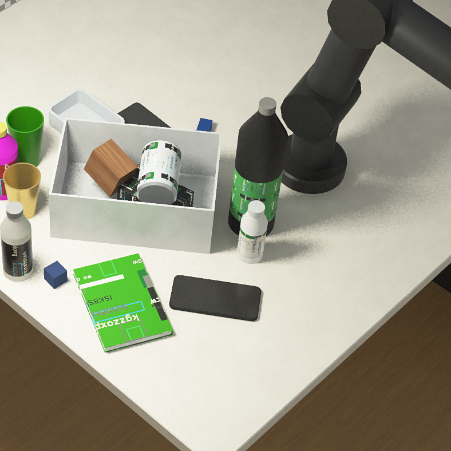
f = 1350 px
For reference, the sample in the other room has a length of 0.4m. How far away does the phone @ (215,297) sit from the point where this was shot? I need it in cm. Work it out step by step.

True size ~ 15.8 cm
Edge pixels: (171, 291), (258, 304)
Size in the image = sqrt((258 - 171)**2 + (304 - 291)**2) = 88 px
Distance from the camera = focal length * true size / size in the image = 1350 * 15.8 / 88 = 242.4 cm
